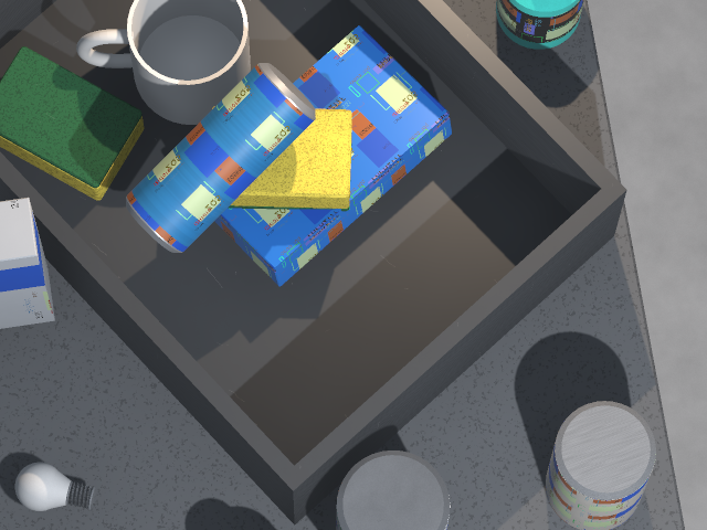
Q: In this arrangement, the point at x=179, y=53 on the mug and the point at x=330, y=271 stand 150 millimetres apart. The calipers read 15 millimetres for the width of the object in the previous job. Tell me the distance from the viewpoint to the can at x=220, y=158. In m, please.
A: 2.1
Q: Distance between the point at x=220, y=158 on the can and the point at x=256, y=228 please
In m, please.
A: 0.08
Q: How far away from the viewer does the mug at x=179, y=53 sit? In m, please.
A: 2.23
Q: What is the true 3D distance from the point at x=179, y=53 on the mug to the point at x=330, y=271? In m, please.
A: 0.15
